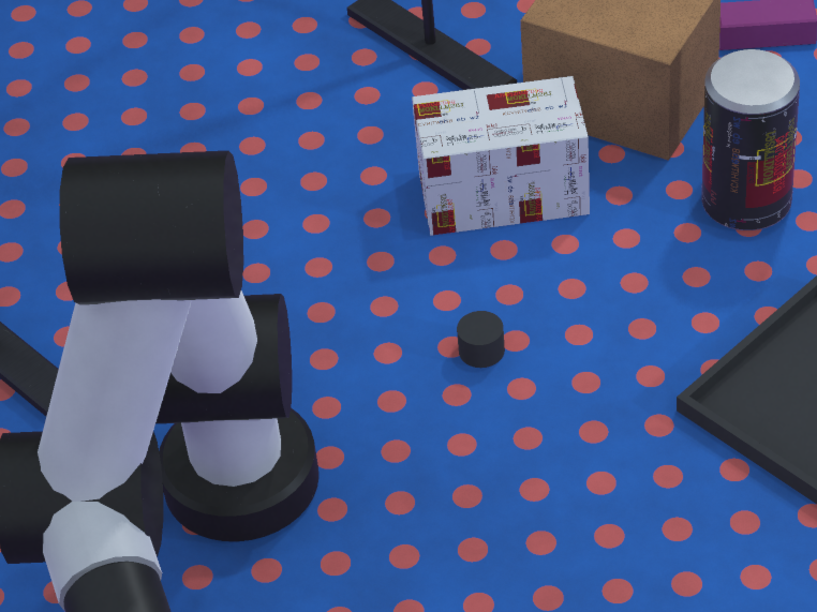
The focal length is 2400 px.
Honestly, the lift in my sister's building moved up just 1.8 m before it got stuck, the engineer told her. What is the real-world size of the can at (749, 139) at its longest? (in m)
roughly 0.13 m
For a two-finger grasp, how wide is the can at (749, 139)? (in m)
roughly 0.06 m
